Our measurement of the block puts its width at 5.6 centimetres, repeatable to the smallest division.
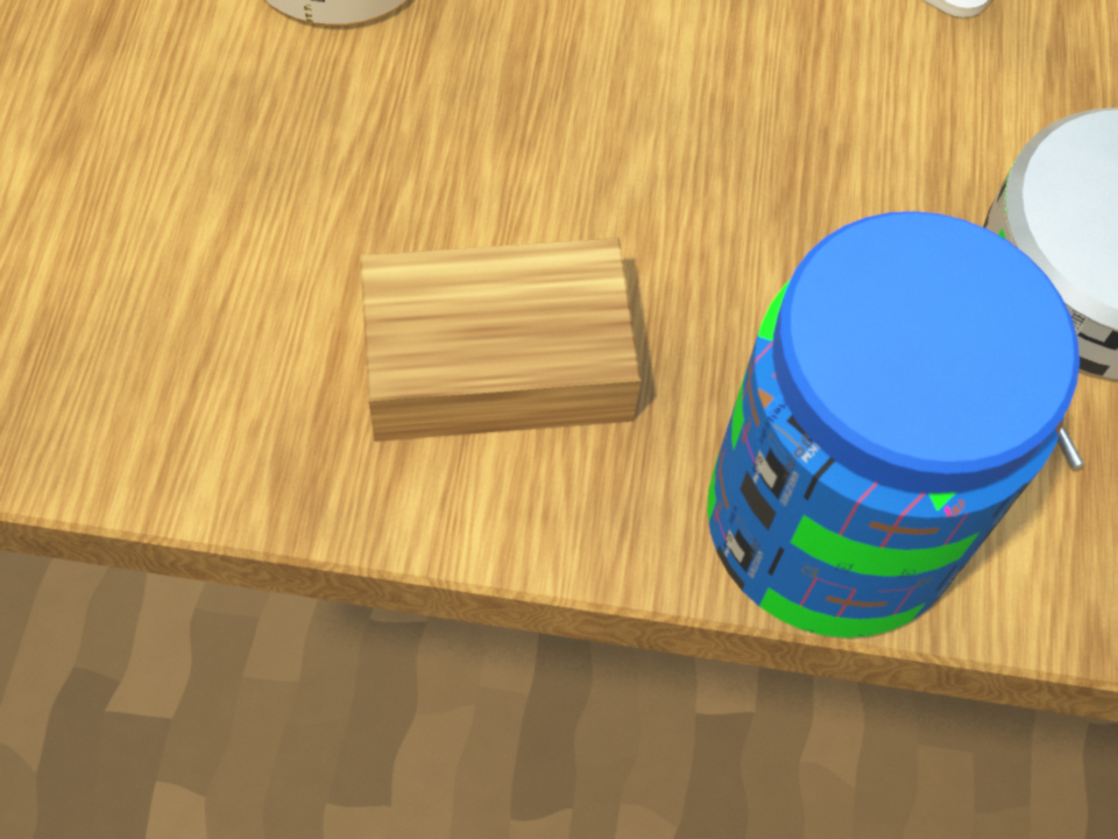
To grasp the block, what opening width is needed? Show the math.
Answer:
True size = 5.6 cm (given)
There's nothing to calculate: the width is 5.6 cm.
